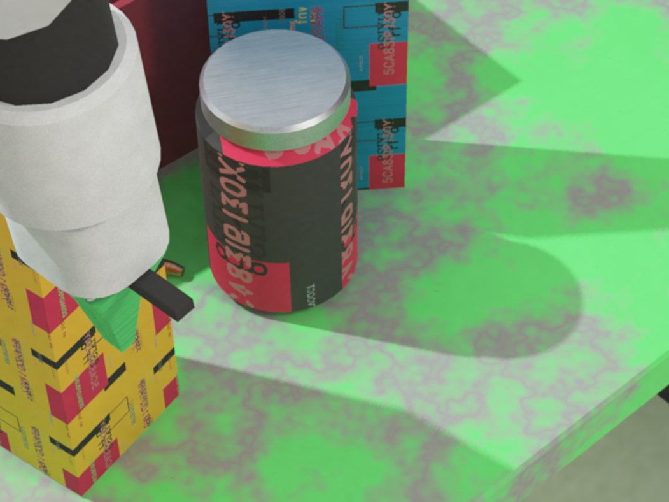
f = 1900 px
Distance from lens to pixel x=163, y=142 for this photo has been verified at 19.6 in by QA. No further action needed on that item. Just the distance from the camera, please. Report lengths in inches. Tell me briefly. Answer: No need to estimate: it's 19.6 in.
